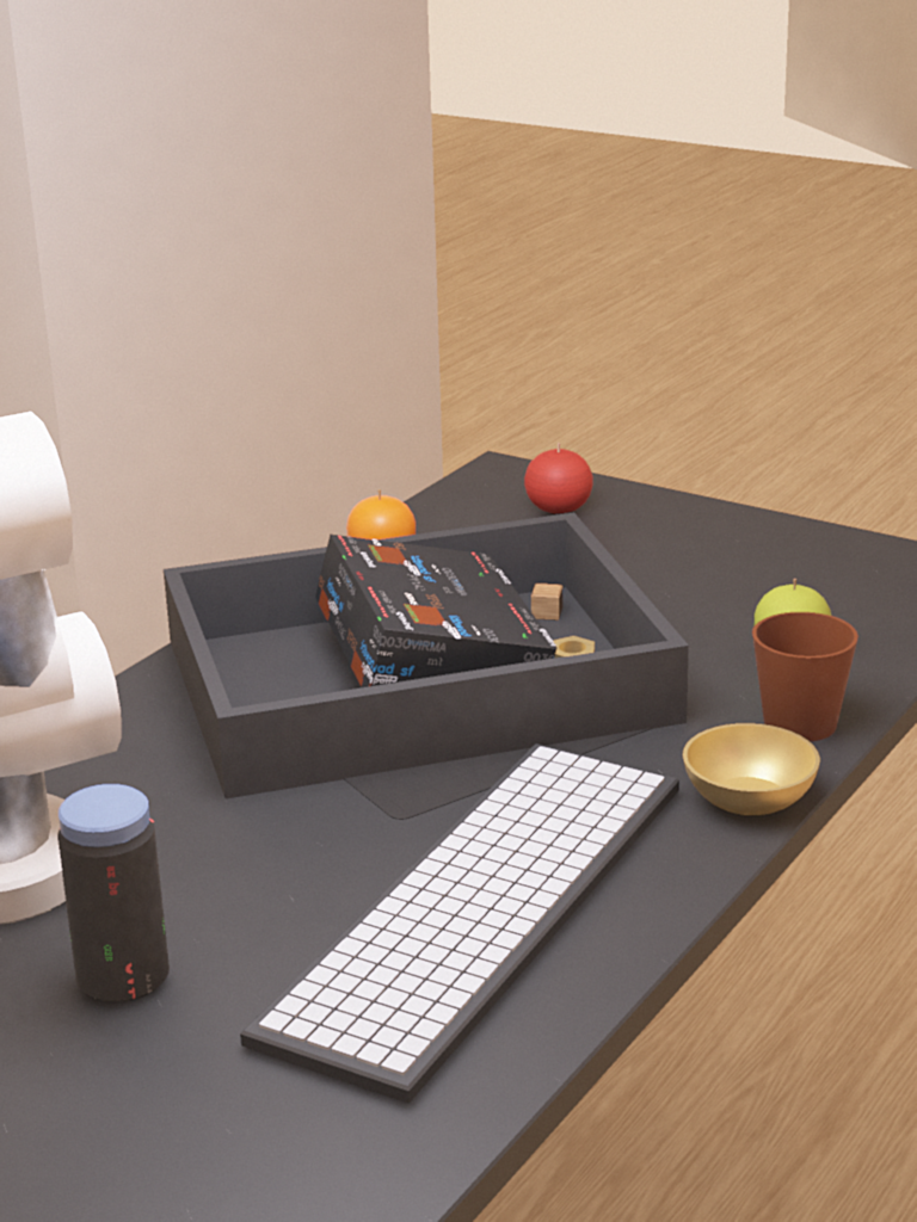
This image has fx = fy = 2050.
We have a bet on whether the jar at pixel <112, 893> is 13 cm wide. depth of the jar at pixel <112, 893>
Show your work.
True size ≈ 6.4 cm
Edges: (66, 899), (161, 887)
Size in the image = √((161 − 66)² + (899 − 887)²) = 96 px
Depth = focal length × true size ÷ size in the image = 2050 × 6.4 ÷ 96 = 136.7 cm
